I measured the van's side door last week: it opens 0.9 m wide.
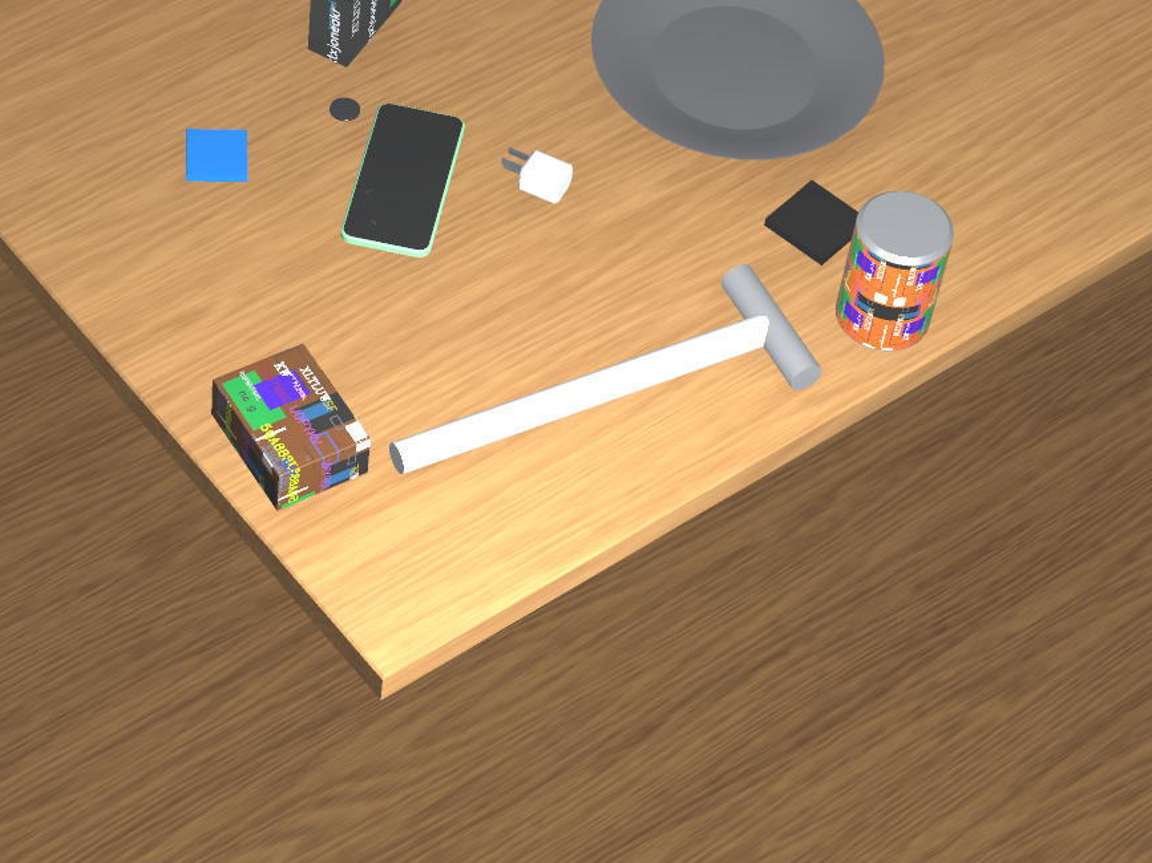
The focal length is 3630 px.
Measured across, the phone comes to 0.07 m.
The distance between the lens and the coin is 2.9 m.
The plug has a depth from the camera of 2.84 m.
